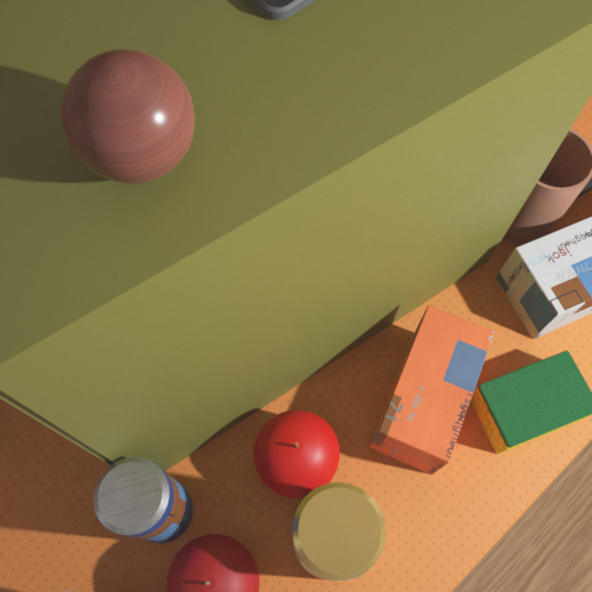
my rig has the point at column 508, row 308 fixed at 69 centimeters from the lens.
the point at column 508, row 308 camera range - 69 centimeters
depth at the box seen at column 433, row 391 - 58 centimeters
